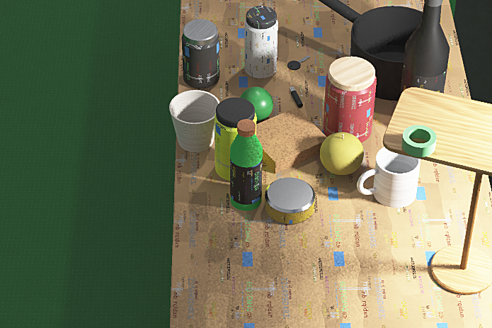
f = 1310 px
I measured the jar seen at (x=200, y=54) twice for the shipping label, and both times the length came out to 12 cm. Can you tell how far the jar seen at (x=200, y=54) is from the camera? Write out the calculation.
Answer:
True span ≈ 12.0 cm (from the question)
Endpoints: (200, 19), (200, 88)
Span in the image = 88 - 19 = 69 px
Distance from the camera = focal length · true span / span in the image = 1310 · 12.0 / 69 = 227.8 cm
